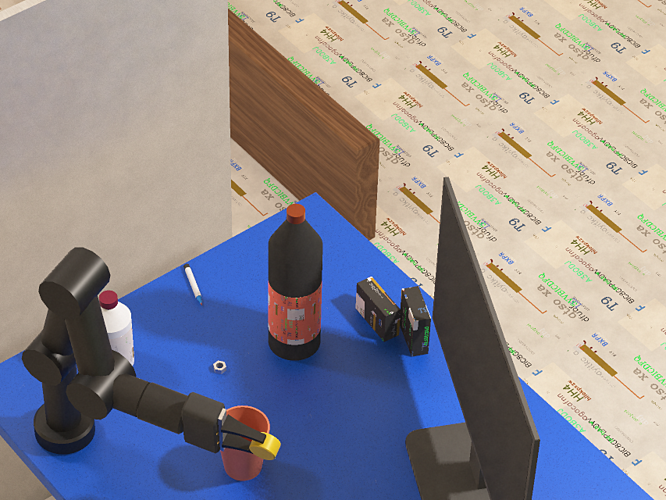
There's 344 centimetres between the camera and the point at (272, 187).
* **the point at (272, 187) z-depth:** 344 centimetres
